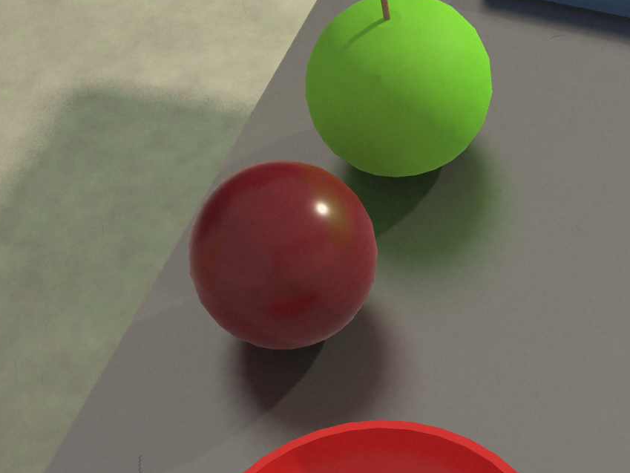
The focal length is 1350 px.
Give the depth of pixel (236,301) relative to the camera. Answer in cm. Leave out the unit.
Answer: 45
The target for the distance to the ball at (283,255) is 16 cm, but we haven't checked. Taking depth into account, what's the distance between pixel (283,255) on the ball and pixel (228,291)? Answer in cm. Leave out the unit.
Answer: 2.3
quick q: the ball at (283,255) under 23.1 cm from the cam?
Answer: no
